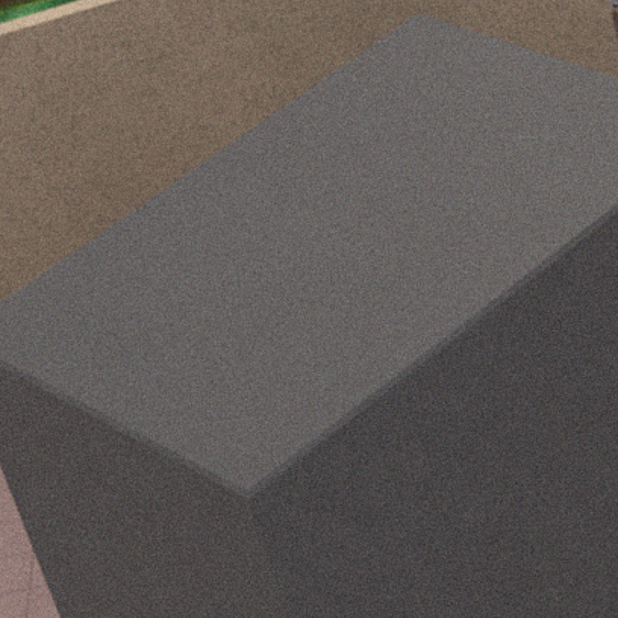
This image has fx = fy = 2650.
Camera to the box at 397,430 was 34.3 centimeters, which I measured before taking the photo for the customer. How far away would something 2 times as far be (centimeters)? 68.6
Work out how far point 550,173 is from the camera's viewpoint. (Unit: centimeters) 37
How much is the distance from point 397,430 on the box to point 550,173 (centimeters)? 4.9
